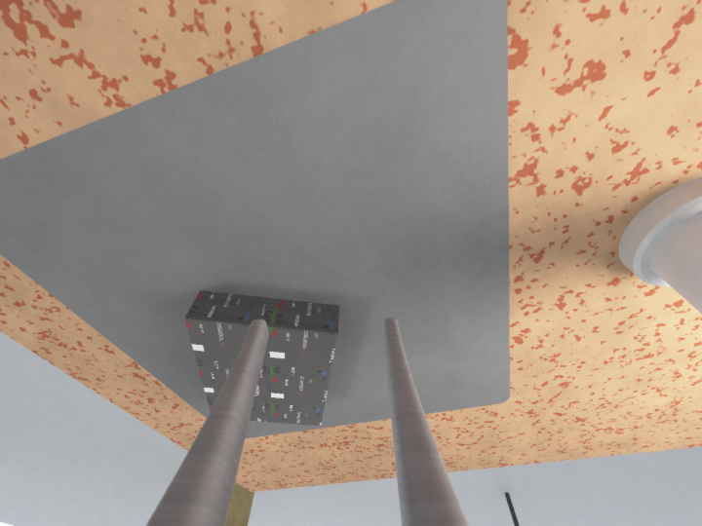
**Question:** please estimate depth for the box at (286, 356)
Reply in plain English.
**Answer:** About 291 mm.

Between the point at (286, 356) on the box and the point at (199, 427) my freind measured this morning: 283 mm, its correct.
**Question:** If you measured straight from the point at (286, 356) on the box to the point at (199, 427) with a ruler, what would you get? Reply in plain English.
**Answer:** 283 mm, going by the figure you gave.

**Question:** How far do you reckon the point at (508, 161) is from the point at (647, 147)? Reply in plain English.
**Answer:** 89 mm

